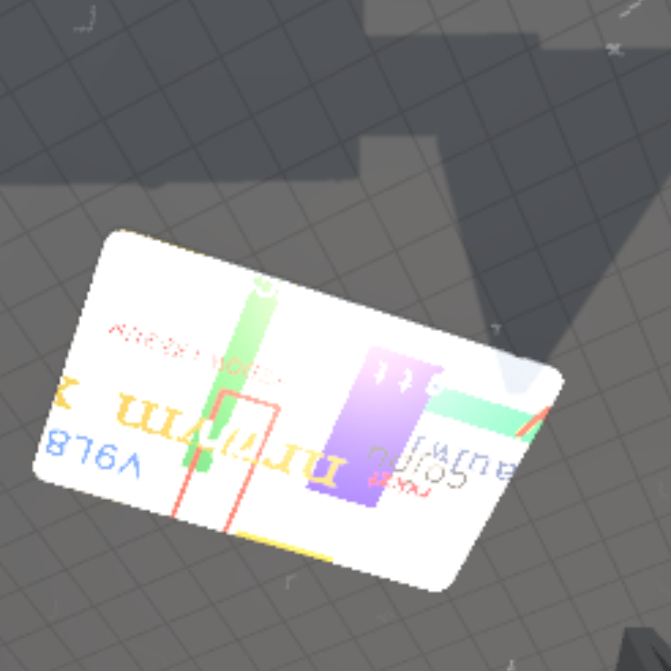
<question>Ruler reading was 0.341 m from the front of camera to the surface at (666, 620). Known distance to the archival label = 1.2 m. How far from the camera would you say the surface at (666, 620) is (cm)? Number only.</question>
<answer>34.1</answer>
